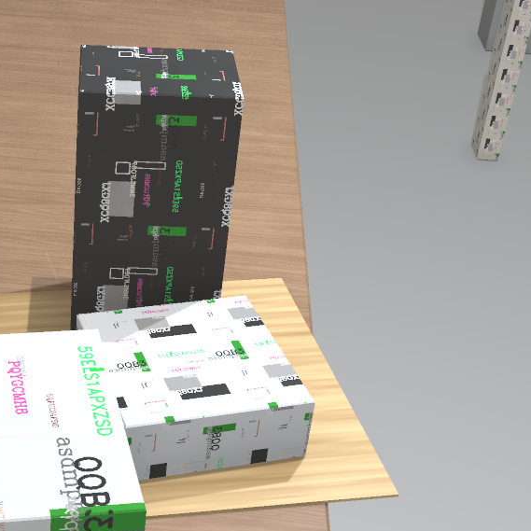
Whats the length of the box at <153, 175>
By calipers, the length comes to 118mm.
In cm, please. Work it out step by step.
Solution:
Actual size = 11.8 cm (as stated)
No estimate is needed, so the answer is 11.8 cm.
